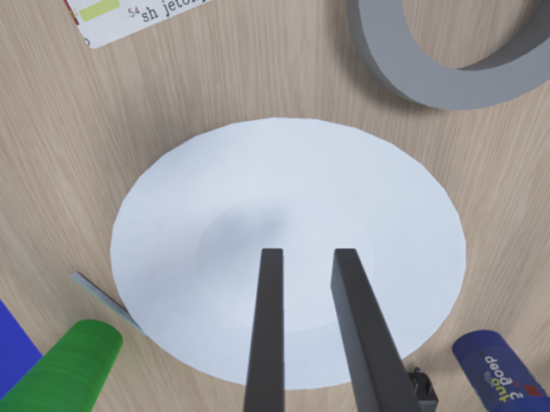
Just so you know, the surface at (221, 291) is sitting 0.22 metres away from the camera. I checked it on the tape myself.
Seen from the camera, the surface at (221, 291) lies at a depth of 0.22 metres.
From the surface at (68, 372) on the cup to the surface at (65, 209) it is 0.13 metres.
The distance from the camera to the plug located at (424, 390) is 0.25 metres.
